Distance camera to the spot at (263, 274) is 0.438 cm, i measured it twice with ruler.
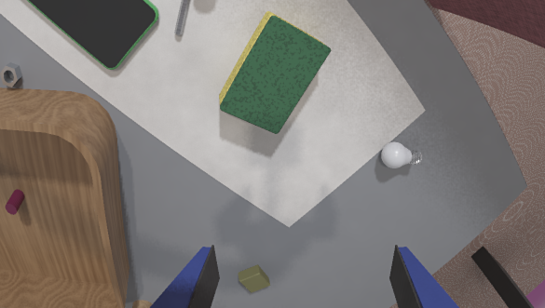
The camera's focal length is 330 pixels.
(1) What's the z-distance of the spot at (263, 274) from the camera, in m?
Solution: It looks closer to 0.438 m, so I'd double-check that 0.438 cm.
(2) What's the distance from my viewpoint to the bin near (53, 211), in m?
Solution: 0.334 m.
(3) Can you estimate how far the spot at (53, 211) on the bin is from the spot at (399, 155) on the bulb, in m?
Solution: 0.405 m.
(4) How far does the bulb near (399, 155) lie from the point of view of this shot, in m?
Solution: 0.348 m.
